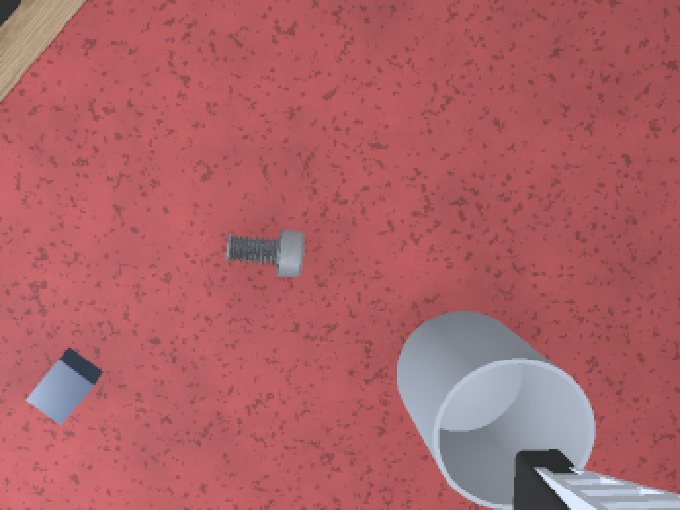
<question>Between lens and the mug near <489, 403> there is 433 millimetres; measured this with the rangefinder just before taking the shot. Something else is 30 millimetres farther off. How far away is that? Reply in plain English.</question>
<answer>It works out to 463 millimetres.</answer>
